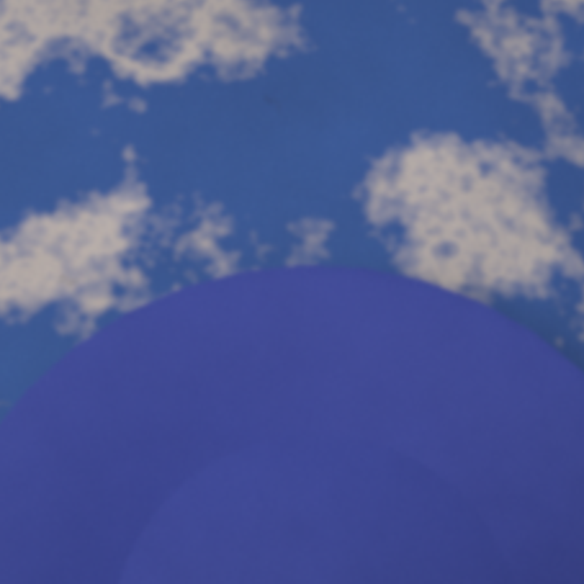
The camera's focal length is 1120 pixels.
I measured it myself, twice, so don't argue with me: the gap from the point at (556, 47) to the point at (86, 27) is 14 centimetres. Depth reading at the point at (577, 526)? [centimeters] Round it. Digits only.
26

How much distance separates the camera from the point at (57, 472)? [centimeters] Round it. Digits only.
26

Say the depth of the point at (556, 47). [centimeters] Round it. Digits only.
34

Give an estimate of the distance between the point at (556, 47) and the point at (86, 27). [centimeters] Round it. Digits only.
14

